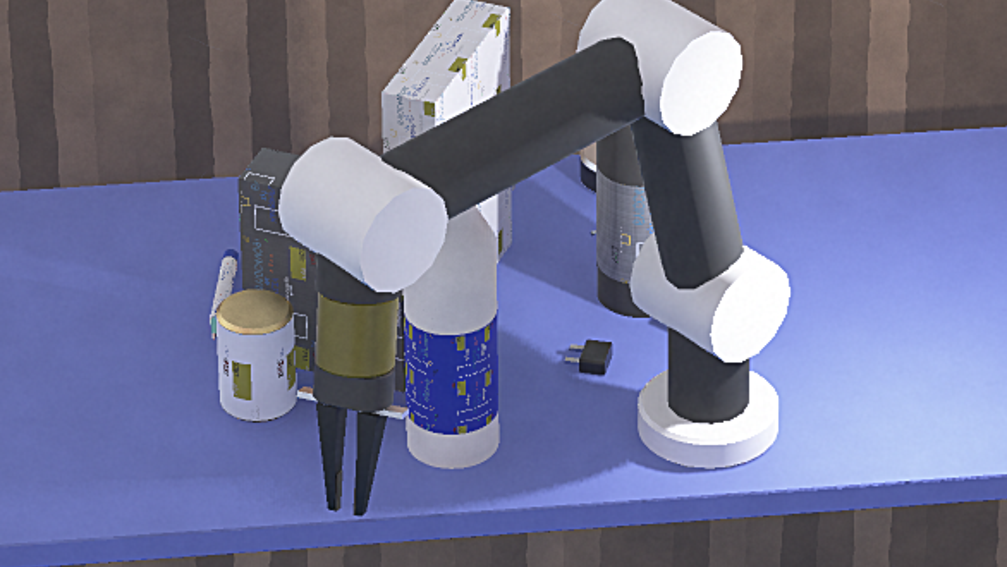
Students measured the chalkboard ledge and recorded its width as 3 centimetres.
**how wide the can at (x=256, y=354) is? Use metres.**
0.07 m.

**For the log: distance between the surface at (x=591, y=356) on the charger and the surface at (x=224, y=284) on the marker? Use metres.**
0.39 m.

